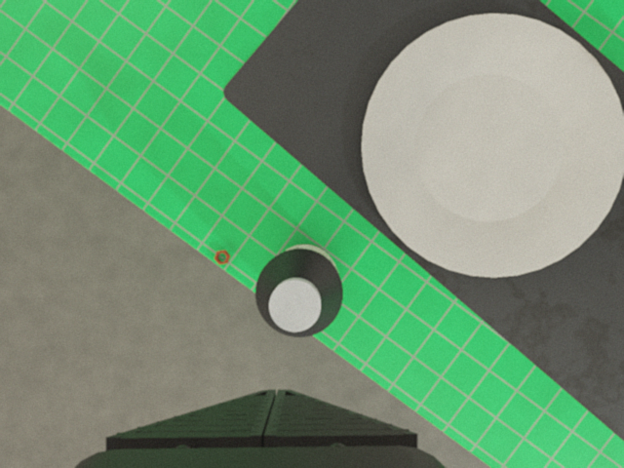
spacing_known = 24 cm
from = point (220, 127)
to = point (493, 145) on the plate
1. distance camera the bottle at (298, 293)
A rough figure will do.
23 cm
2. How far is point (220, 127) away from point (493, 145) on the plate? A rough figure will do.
24 cm
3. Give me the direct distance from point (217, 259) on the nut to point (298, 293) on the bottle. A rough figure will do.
17 cm
